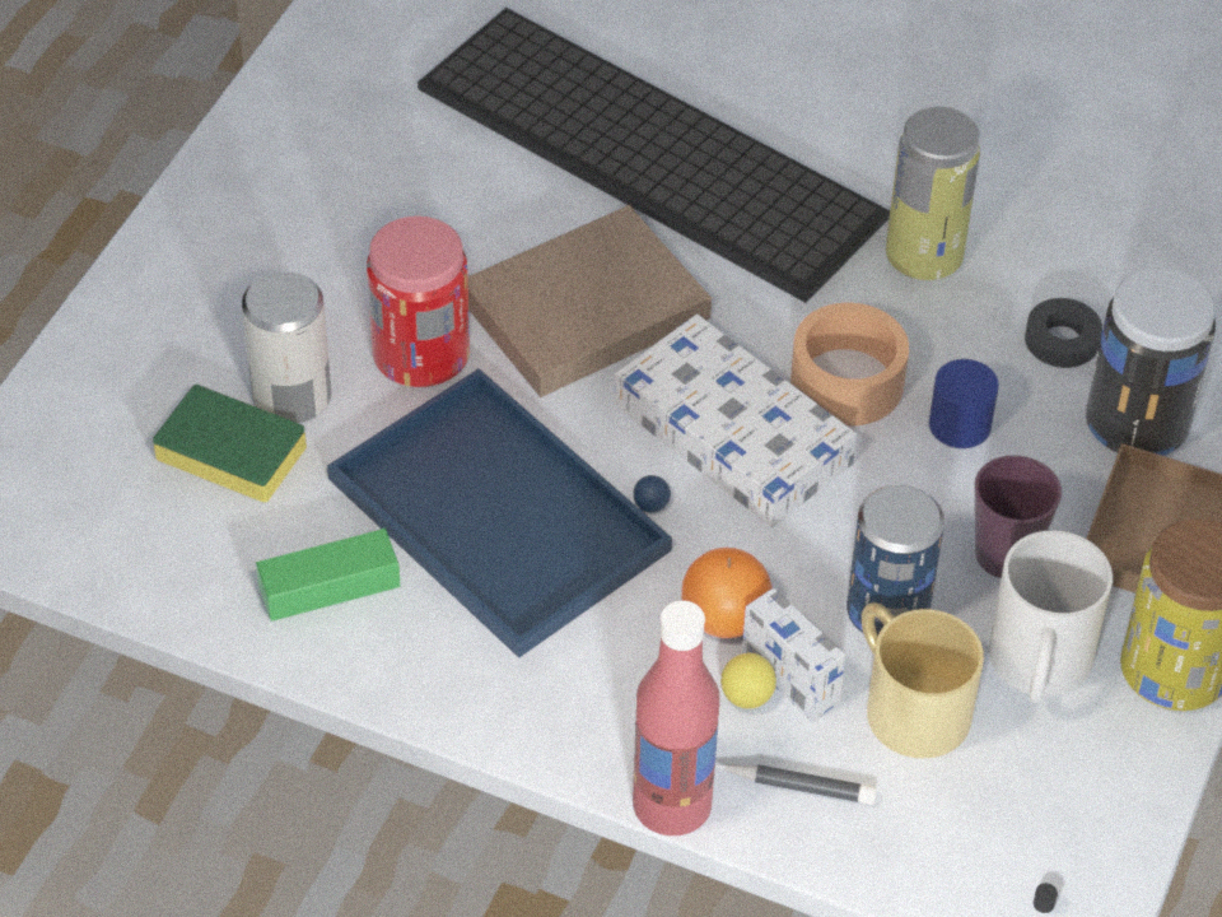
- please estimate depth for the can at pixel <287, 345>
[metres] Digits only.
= 2.38
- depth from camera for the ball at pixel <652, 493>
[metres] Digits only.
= 2.38
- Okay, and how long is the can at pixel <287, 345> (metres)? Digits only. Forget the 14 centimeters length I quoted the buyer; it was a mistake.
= 0.13
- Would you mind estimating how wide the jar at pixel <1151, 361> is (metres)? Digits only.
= 0.09
